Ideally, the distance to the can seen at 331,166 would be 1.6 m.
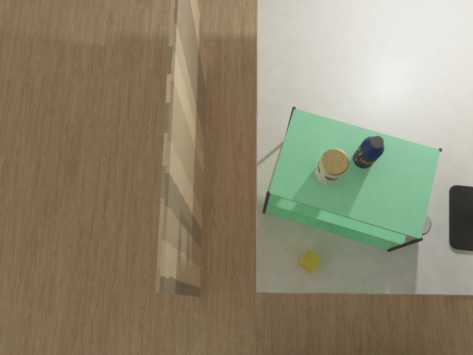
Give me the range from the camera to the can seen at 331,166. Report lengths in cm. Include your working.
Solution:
Physical size ≈ 7.0 cm
Endpoints: (320, 159), (343, 174)
Apparent size = √((343 − 320)² + (174 − 159)²) = 27 px
Focal length ≈ 480 px
Distance = focal length × physical size / apparent size = 480 × 7.0 / 27 = 124.4 cm
